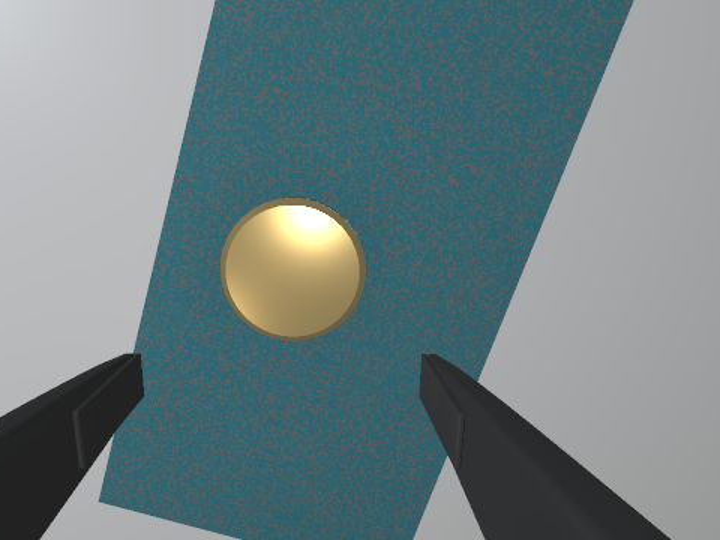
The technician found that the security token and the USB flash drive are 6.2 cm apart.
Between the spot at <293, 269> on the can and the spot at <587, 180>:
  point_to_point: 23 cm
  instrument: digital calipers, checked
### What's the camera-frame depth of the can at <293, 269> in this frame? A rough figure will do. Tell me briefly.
That's 27 cm.

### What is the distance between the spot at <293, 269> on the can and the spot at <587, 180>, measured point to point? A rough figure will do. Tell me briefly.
From what you told me, 23 cm.

